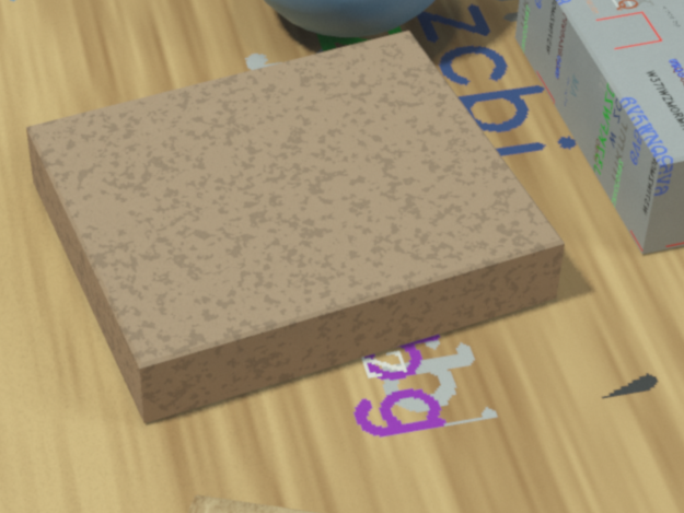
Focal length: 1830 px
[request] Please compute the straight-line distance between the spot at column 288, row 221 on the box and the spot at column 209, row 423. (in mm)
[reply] 52 millimetres
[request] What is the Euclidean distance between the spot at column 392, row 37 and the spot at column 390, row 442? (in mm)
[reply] 122 millimetres
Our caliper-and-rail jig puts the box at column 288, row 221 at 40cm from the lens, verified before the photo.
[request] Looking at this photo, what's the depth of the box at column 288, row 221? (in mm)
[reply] 400 millimetres
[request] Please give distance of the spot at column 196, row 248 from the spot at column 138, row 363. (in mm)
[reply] 34 millimetres
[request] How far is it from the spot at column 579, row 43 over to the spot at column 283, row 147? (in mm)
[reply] 76 millimetres
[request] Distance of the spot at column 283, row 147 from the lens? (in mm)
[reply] 417 millimetres
